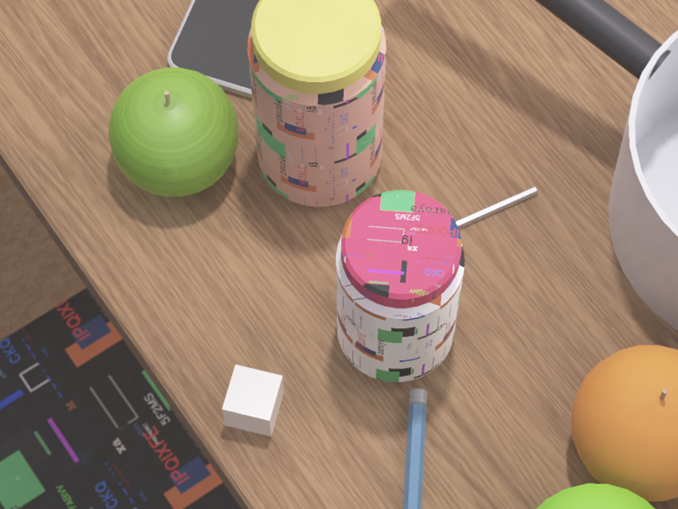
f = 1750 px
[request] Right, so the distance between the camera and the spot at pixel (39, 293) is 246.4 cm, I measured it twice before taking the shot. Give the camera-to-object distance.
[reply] 246.4 cm
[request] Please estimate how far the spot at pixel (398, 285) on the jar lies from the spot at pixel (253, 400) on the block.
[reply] 15.6 cm
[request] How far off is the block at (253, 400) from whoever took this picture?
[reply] 120.3 cm
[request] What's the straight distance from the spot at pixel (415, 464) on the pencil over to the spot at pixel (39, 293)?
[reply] 134.8 cm
